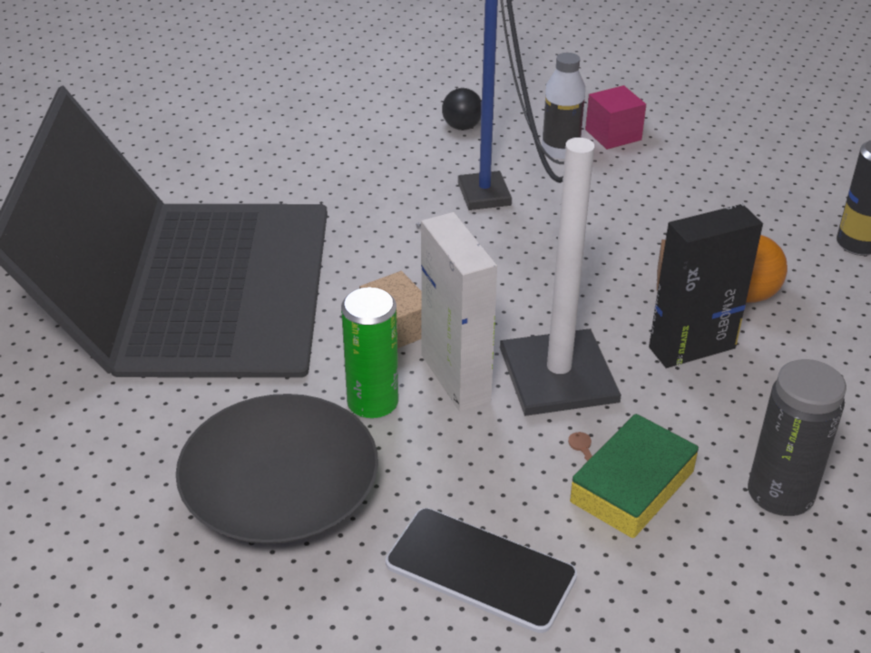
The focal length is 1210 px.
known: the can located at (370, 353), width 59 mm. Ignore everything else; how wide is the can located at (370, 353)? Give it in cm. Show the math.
True size ≈ 5.9 cm (given)
No estimate is needed, so the answer is 5.9 cm.
